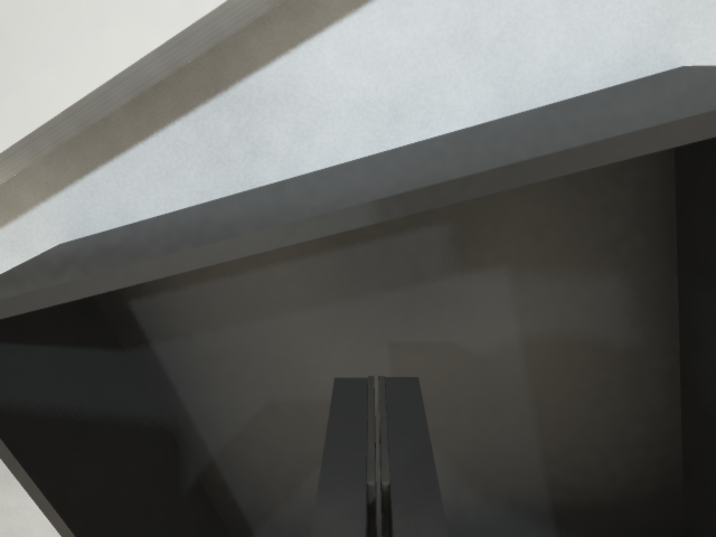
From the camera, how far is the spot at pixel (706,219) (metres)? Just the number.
0.1
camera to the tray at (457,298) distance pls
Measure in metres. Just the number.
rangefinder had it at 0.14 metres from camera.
0.14
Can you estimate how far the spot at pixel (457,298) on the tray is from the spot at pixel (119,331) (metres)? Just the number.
0.12
